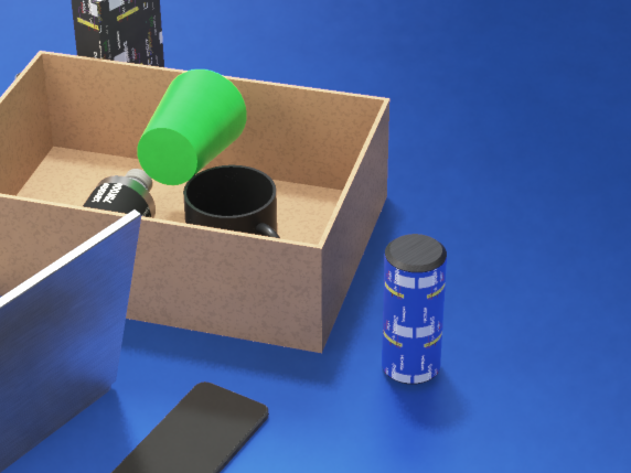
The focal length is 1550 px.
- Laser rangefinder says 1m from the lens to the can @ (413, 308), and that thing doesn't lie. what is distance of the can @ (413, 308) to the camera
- The camera is 1m from the can @ (413, 308).
